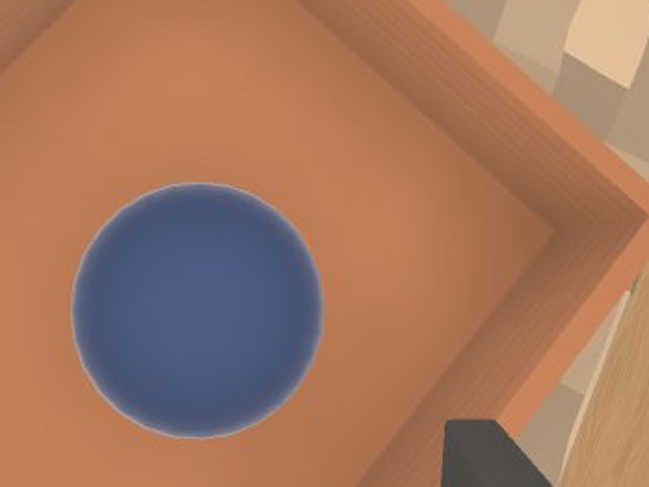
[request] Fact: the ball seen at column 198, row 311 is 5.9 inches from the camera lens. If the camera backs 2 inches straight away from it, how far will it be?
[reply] Going by the figure you gave, it's 7.9 inches.
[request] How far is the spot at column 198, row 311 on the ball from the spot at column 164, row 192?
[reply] It comes to 1.2 inches.
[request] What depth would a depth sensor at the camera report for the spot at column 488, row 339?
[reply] 8.4 inches from the camera.
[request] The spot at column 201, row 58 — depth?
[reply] 8.3 inches from the camera.
